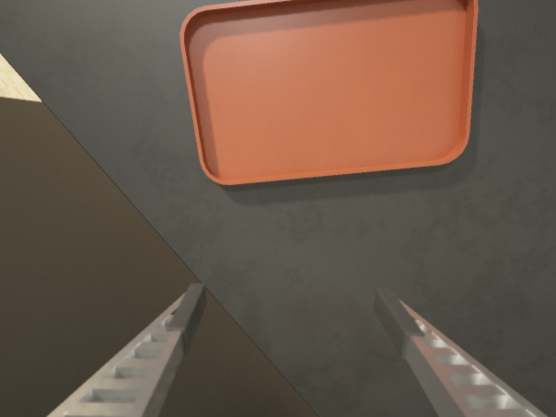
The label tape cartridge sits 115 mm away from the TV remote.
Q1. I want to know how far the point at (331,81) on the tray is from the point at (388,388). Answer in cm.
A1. 26.4 centimeters

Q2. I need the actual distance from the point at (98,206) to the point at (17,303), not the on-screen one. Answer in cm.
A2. 31.2 centimeters

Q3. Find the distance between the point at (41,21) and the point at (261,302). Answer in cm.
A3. 25 centimeters

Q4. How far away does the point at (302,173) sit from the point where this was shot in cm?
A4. 20.1 centimeters

